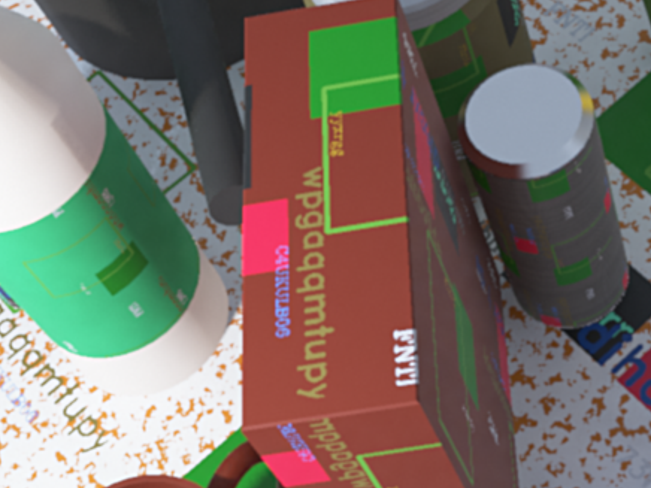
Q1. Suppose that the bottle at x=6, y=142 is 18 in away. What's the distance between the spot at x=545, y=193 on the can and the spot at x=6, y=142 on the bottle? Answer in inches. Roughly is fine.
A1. 6 in

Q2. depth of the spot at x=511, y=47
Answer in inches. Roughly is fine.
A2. 21 in

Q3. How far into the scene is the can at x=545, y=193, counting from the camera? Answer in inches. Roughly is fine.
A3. 19 in

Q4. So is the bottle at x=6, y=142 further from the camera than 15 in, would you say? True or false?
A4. true

